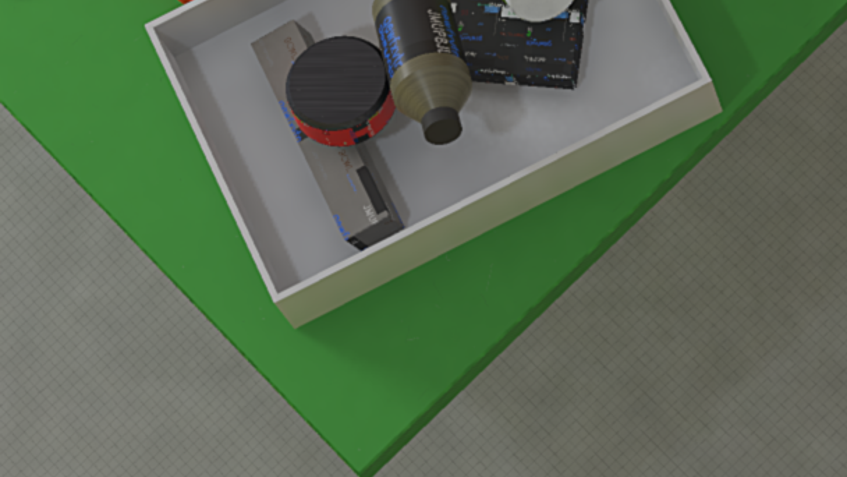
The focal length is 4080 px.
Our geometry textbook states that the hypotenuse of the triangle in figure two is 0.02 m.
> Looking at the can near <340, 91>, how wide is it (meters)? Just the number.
0.08
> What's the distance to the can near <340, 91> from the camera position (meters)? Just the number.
3.2
